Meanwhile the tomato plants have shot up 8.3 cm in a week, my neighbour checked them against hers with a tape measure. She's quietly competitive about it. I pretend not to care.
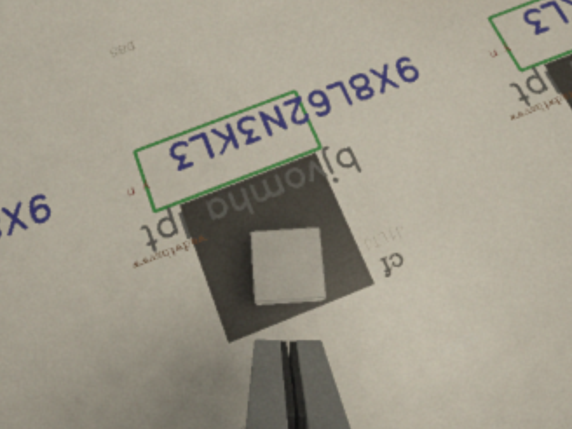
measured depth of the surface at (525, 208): 24.6 cm
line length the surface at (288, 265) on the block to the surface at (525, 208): 11.8 cm
